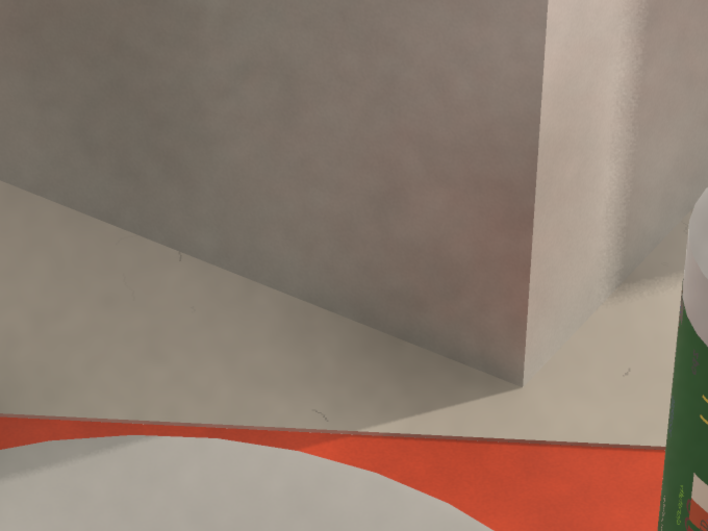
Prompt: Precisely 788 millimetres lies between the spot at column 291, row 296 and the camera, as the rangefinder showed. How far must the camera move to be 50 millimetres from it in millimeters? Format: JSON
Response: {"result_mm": 738}

